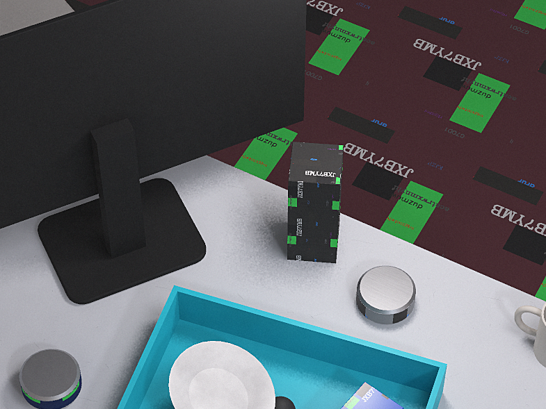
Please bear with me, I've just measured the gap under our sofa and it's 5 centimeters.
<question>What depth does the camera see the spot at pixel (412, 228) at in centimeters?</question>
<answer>About 337 centimeters.</answer>
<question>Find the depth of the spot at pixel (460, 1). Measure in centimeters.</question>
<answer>It's 374 centimeters away.</answer>
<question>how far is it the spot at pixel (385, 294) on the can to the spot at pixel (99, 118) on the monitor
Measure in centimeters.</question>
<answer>~49 centimeters</answer>
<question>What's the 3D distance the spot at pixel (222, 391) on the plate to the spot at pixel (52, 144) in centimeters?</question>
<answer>About 41 centimeters, straight-line.</answer>
